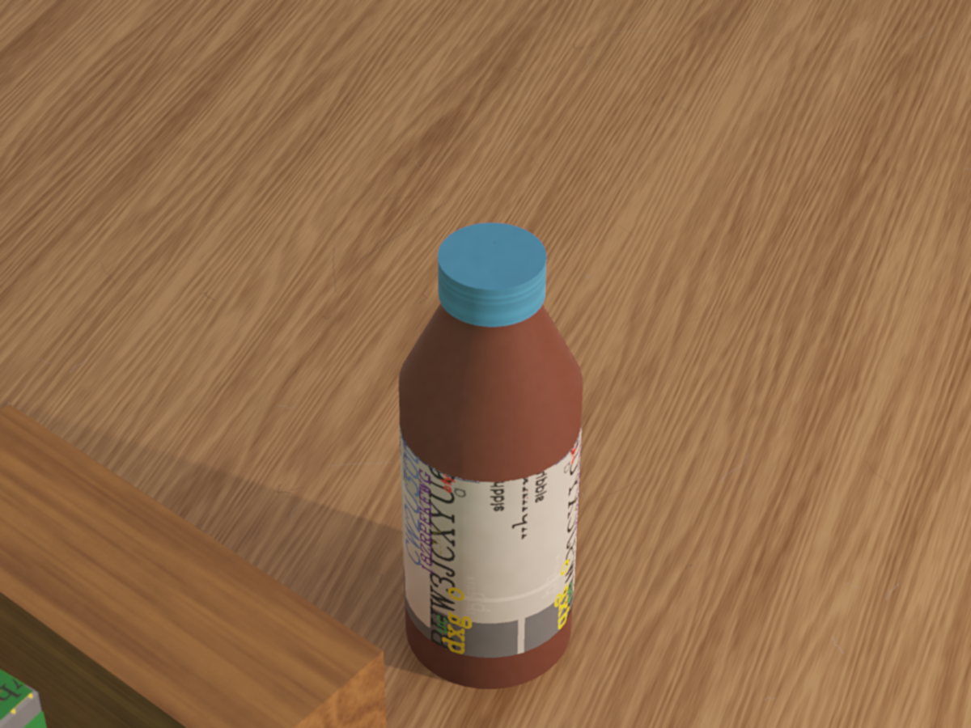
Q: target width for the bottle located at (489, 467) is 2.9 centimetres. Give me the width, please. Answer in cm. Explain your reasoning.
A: Depth ≈ 61.2 cm
Endpoints: (400, 455), (579, 455)
Span in pixels = 579 - 400 = 179 px
Focal length ≈ 2100 px
Physical span = depth · span in pixels / focal length = 61.2 · 179 / 2100 = 5.2 cm
